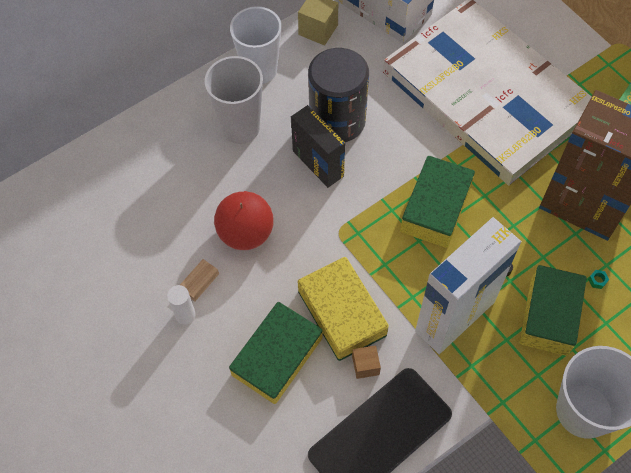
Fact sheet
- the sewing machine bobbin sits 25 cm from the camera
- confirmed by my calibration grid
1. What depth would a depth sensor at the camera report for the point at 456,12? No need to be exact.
124 cm.
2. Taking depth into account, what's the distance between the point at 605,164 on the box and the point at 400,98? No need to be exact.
31 cm.
